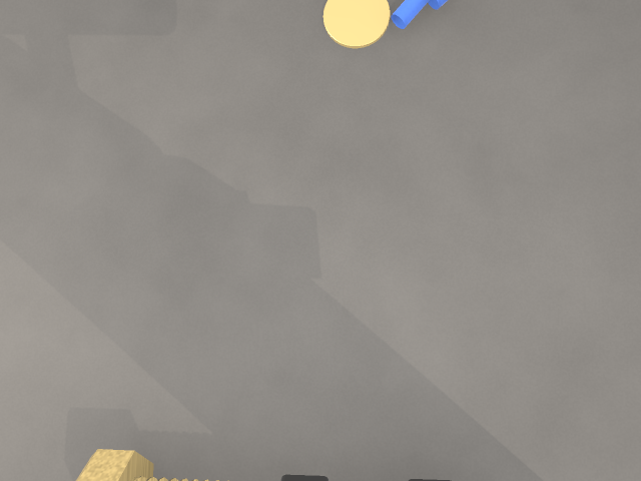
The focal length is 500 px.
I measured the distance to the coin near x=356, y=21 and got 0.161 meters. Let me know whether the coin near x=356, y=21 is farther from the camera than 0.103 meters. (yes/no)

Yes

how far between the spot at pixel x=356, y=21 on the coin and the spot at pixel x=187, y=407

0.134 meters

